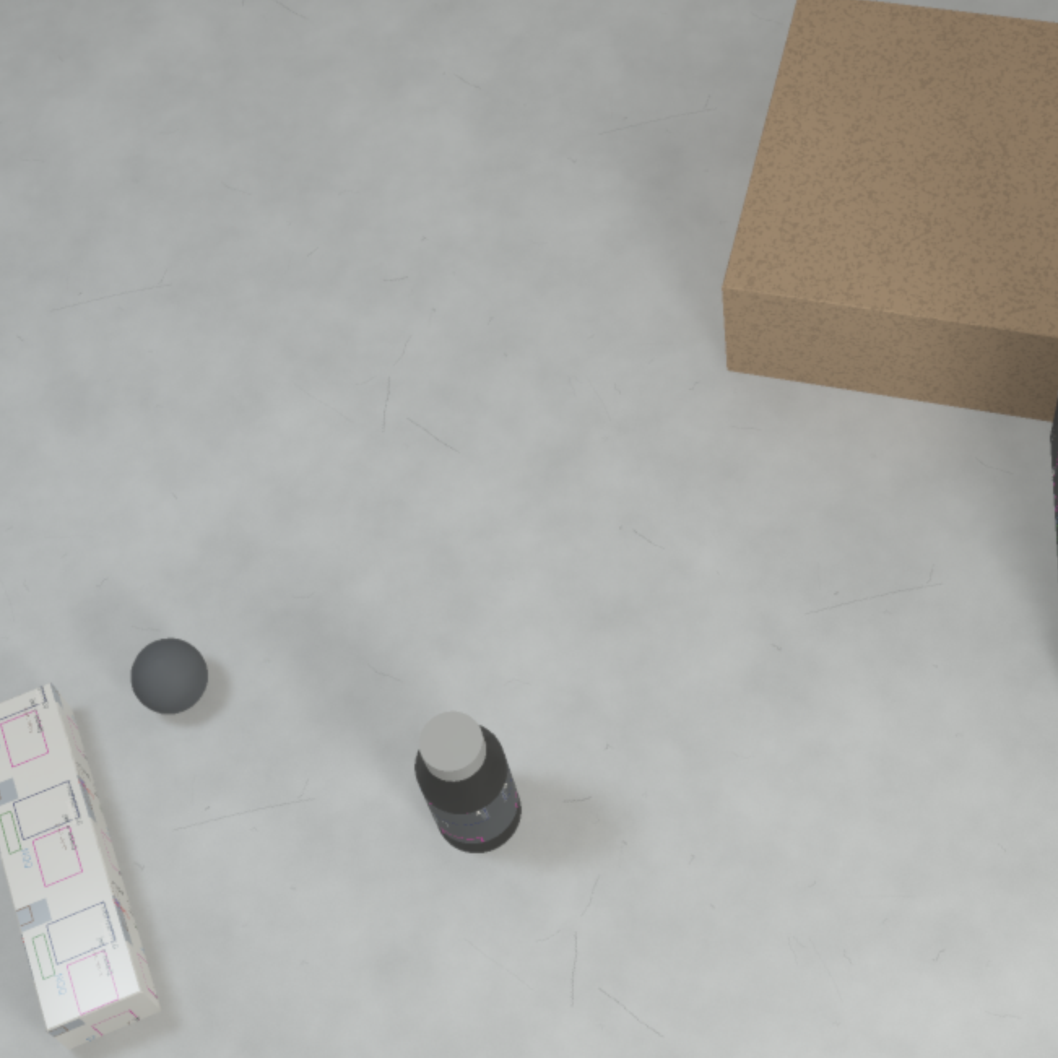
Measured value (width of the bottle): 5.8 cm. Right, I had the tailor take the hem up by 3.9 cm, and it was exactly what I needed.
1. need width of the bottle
It's 5.8 cm.
